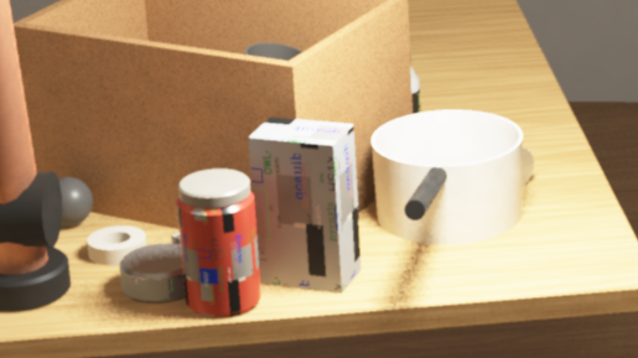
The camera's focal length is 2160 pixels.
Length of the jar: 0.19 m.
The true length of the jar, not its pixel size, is 0.19 m.
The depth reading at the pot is 2.97 m.
